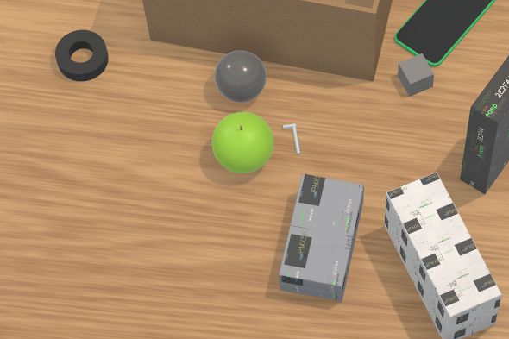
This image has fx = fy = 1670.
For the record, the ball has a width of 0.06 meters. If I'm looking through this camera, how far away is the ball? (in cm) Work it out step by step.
Real size = 6.0 cm (from the question)
Edge pixels: (215, 76), (266, 76)
Apparent size = 266 - 215 = 51 px
Distance = focal length × real size / apparent size = 1670 × 6.0 / 51 = 196.5 cm
